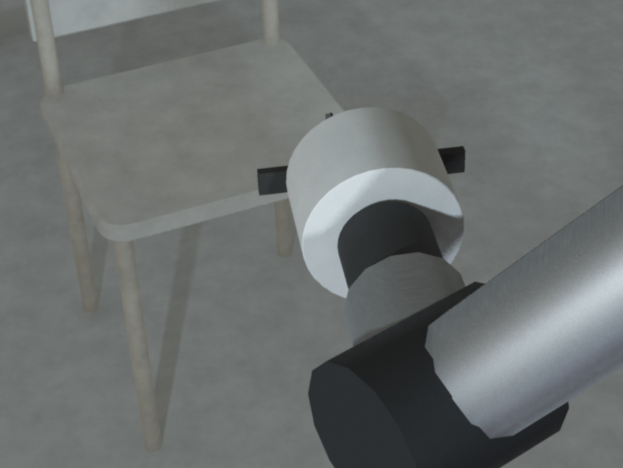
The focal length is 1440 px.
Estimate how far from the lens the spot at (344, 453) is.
I'd estimate 63.7 cm.

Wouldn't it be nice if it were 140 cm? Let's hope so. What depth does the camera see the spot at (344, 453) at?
Depth: 63.7 cm.

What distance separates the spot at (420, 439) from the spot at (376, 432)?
About 2.3 cm.

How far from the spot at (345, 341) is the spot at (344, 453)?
They're about 189.3 cm apart.

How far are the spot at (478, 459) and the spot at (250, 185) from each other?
Estimated: 153.1 cm.

